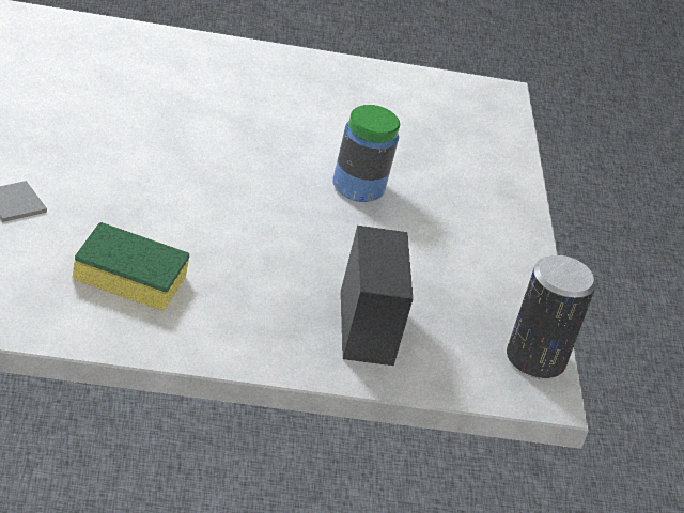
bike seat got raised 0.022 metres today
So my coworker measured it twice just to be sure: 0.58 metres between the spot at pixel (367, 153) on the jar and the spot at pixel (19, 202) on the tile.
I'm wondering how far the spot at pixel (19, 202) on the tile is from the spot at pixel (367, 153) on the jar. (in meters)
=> 0.58 metres, going by the figure you gave.
